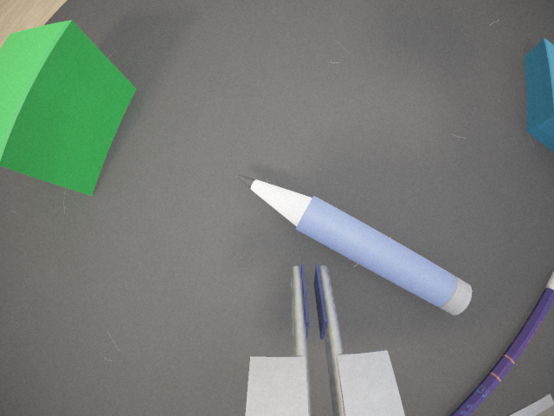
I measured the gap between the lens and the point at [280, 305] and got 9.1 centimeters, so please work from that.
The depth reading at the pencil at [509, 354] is 7.5 centimeters.
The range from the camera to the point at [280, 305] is 9.1 centimeters.
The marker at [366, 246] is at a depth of 8 centimeters.
